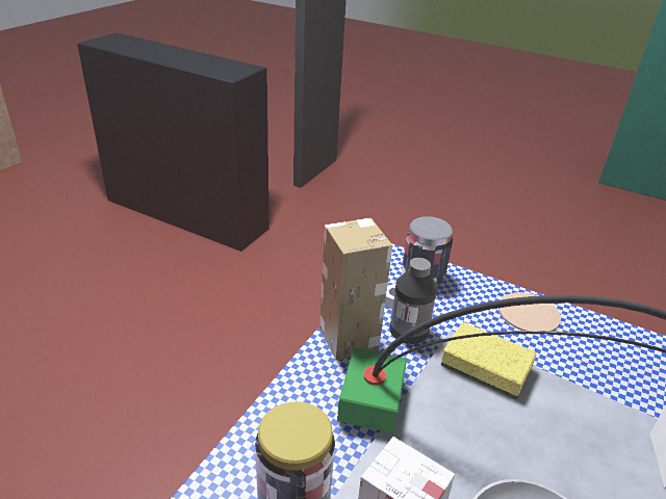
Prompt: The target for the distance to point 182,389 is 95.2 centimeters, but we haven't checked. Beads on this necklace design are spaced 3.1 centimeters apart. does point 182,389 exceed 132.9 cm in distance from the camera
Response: yes

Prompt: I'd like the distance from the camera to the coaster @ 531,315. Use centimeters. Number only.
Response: 93.3

